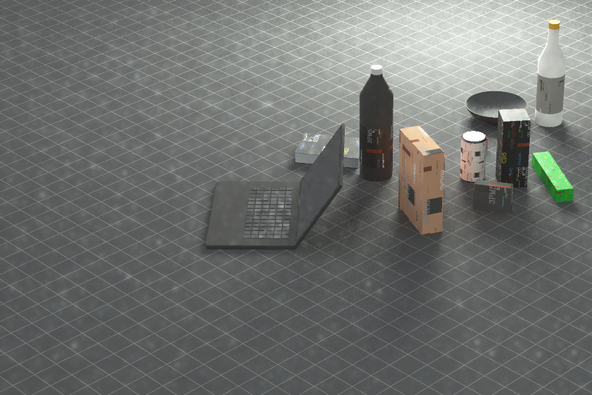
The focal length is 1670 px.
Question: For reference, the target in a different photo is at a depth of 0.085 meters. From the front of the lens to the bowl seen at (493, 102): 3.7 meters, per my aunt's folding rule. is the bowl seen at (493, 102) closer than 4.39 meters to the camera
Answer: yes

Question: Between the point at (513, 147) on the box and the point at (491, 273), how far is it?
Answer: ~0.35 meters

